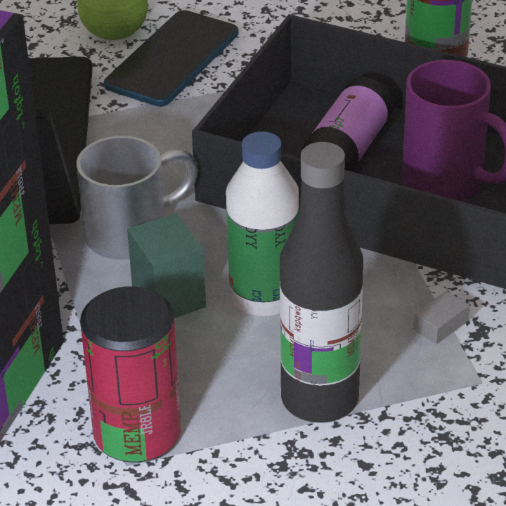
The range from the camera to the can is 1.185 m.
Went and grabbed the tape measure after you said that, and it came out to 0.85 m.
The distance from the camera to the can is 0.85 m.
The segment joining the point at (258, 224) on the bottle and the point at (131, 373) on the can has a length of 0.132 m.
